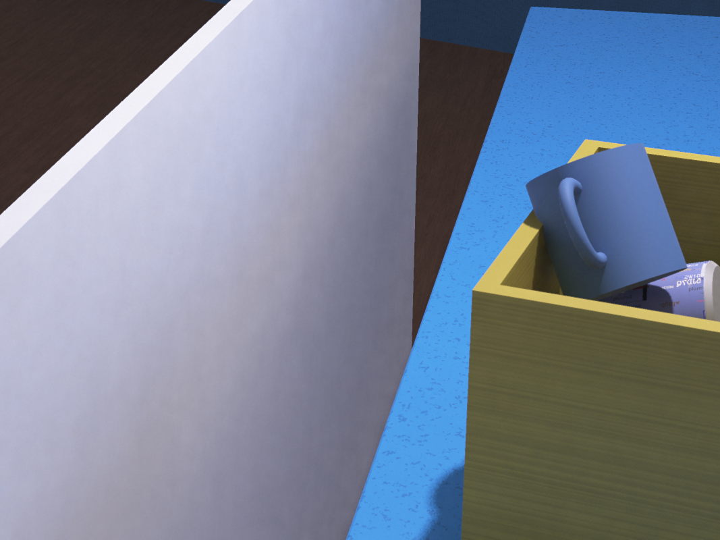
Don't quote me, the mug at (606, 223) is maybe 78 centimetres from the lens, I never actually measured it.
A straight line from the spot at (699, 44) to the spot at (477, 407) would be 139 centimetres long.
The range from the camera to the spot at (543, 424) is 95 centimetres.
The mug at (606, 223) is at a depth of 99 centimetres.
